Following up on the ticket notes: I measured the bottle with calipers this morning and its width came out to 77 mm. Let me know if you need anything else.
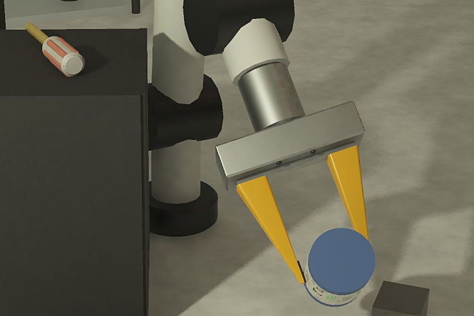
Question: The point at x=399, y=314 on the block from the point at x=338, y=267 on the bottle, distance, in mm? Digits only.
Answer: 197

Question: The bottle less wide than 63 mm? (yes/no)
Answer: no

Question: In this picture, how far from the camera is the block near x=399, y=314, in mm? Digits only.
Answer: 1466

